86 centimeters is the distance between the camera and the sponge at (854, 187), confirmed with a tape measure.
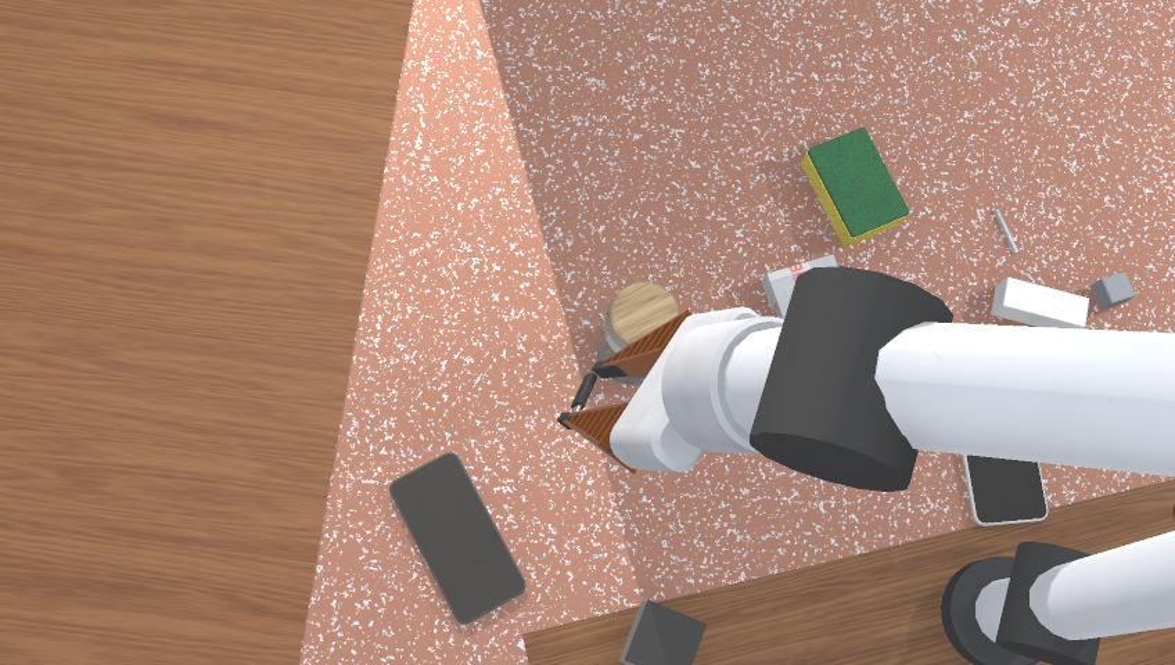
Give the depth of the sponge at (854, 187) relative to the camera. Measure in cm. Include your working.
Distance from the camera ≈ 86.0 cm (as stated)
There's nothing to calculate: the depth is 86.0 cm.
